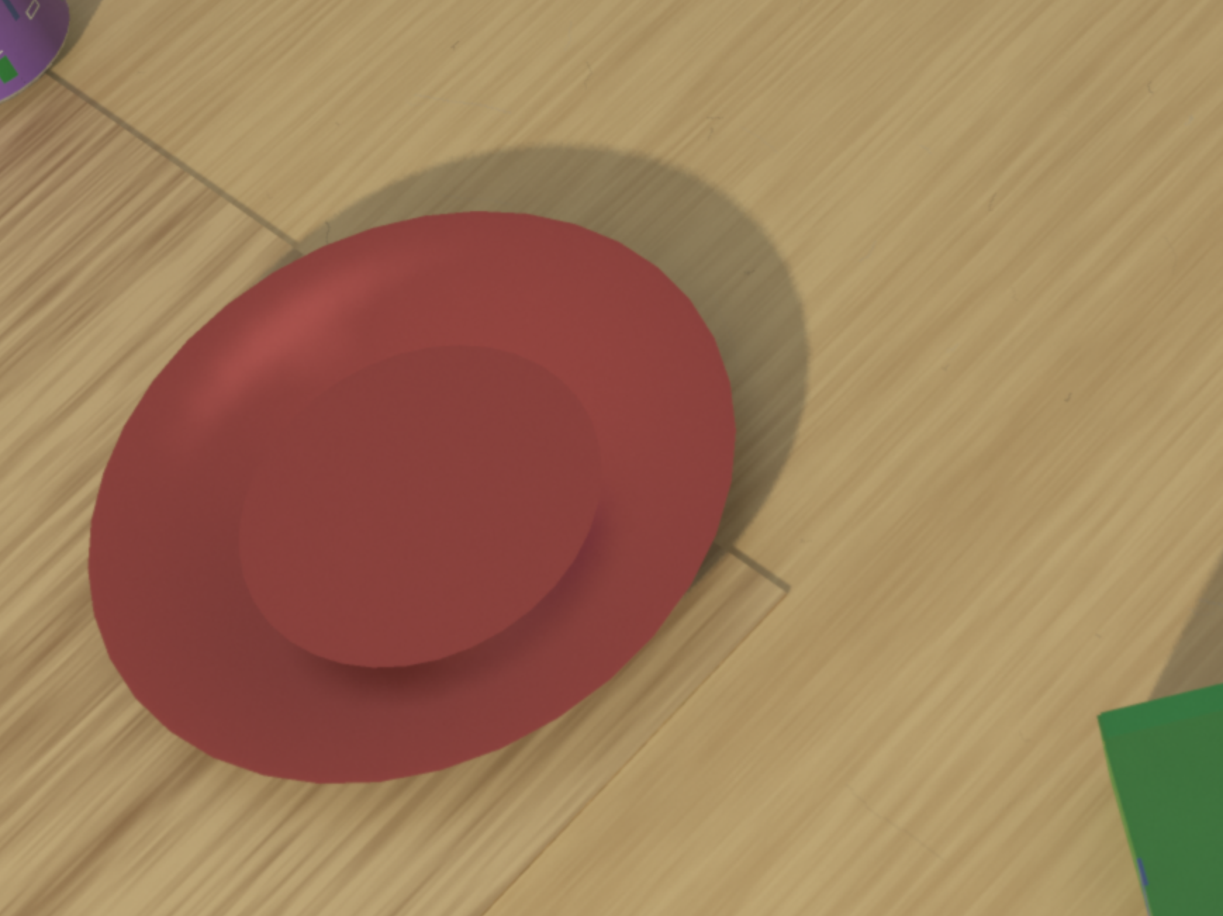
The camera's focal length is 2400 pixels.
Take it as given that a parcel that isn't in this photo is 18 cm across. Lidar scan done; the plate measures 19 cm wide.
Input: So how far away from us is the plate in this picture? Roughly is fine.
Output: 68 cm
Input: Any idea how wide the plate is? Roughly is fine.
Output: 19 cm
